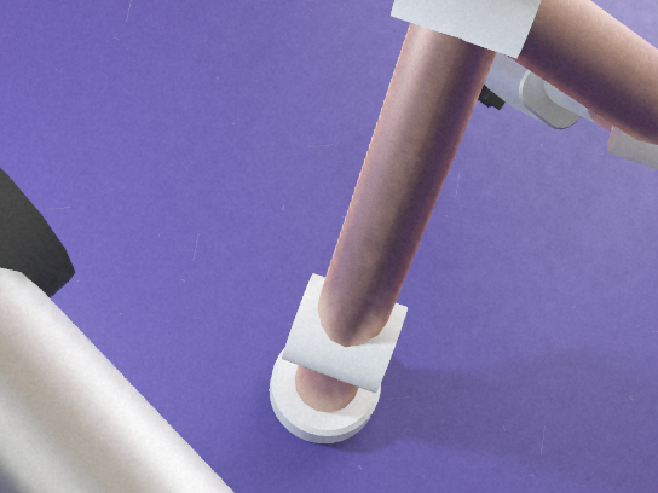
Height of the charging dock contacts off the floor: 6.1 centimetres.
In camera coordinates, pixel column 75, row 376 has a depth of 73.8 centimetres.
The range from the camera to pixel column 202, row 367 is 135.5 centimetres.
